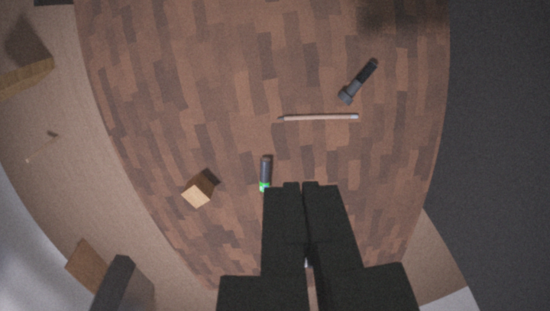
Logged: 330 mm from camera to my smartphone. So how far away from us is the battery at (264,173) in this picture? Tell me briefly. 378 mm or so.
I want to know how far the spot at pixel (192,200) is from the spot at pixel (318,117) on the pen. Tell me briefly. Around 270 mm.
